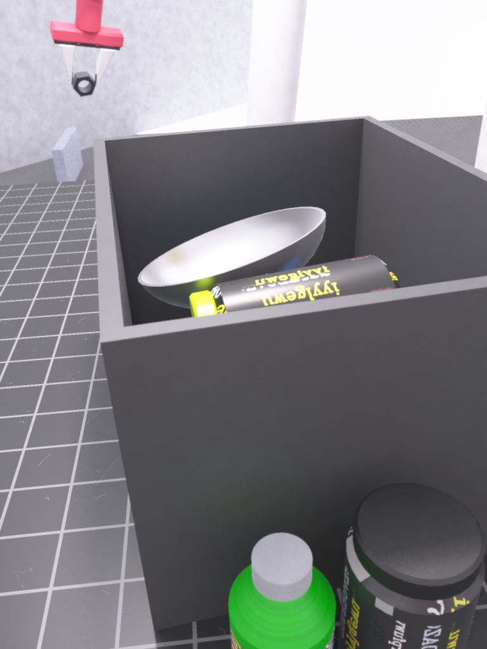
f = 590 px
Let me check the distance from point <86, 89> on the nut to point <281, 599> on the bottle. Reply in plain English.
About 44 in.
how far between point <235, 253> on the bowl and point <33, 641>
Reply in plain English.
Somewhere around 14 in.
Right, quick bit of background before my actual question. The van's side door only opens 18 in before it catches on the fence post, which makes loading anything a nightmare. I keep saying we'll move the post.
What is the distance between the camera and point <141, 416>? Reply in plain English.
About 12 in.
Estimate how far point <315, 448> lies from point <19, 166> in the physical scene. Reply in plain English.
163 in or so.
